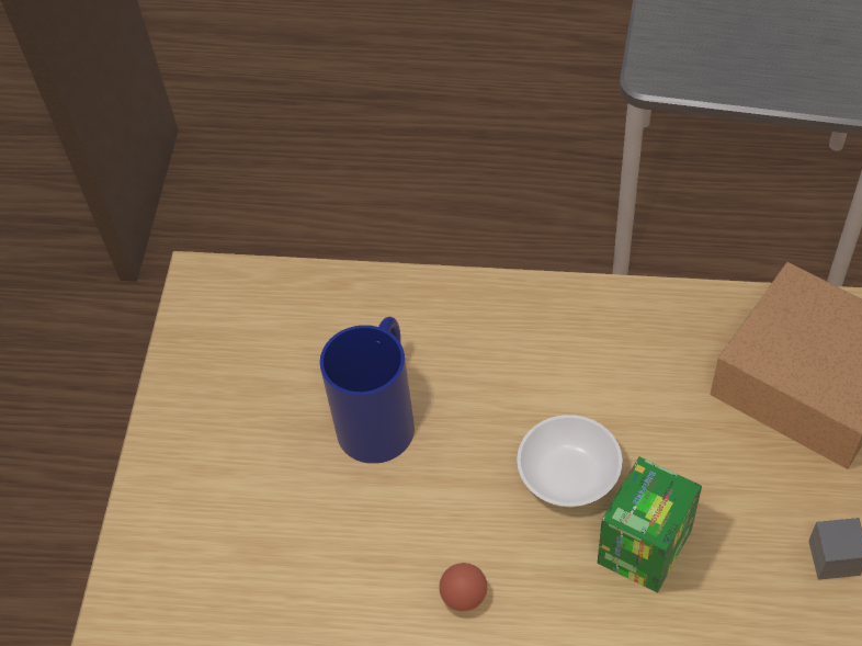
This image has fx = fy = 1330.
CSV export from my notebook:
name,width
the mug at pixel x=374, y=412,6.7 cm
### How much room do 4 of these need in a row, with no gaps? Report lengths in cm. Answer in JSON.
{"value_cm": 26.8}

